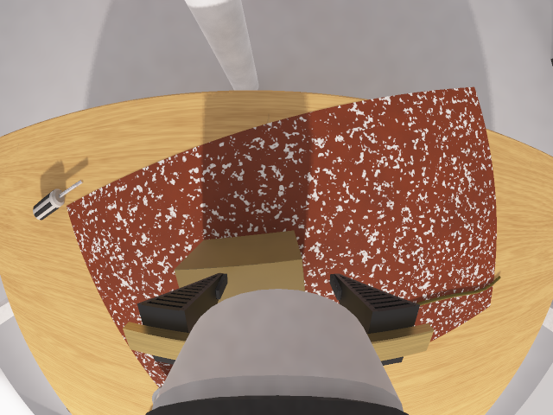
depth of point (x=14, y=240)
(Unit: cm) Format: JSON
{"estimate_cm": 21.9}

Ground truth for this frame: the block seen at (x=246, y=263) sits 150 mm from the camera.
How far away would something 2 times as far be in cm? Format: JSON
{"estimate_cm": 30}

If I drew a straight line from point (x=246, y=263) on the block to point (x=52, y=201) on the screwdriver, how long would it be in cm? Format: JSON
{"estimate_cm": 25.1}

